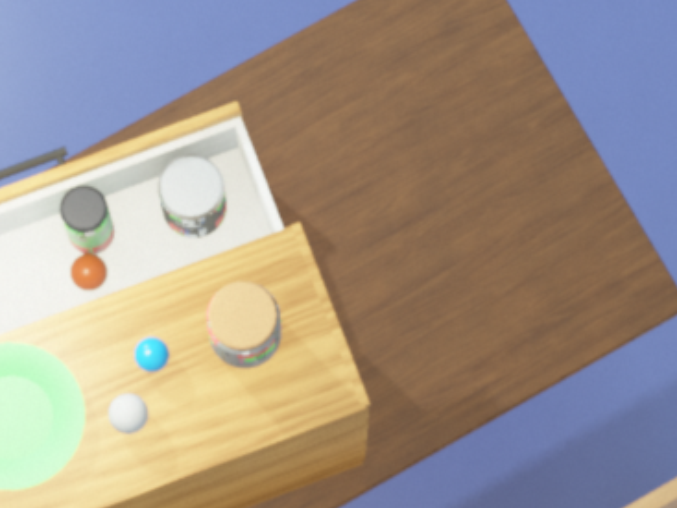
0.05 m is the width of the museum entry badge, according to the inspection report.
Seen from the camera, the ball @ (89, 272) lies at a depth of 3.9 m.
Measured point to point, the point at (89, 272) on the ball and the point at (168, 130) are 0.19 m apart.
